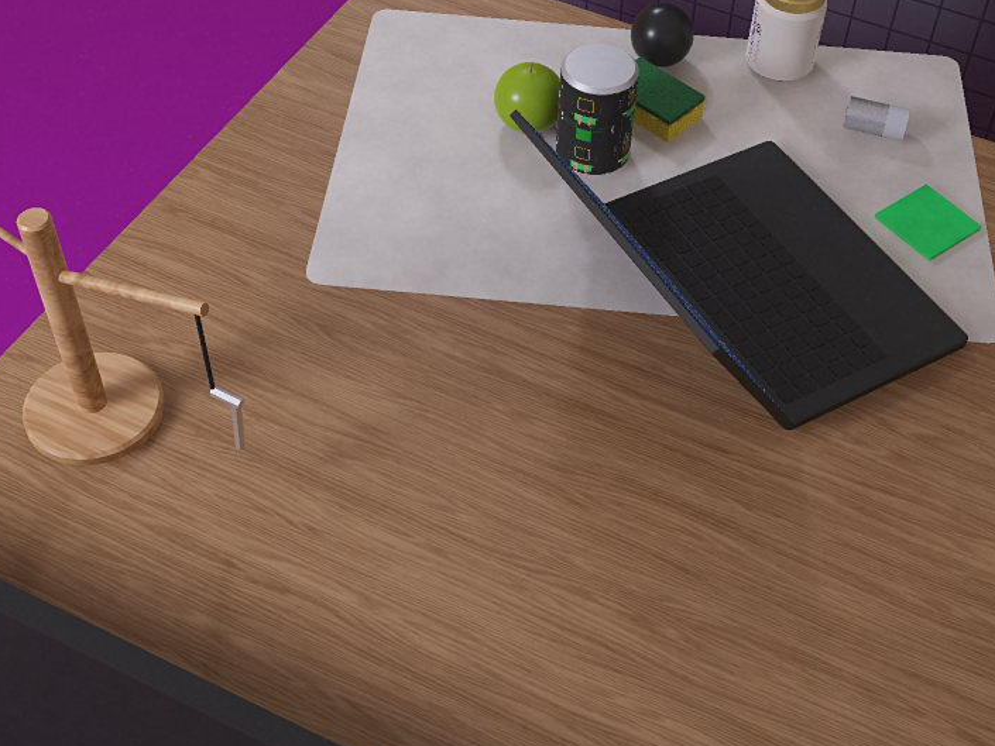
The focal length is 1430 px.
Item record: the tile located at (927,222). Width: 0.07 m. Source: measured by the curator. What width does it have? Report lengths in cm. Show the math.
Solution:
Actual size = 7.0 cm (as stated)
Answer: 7.0 cm
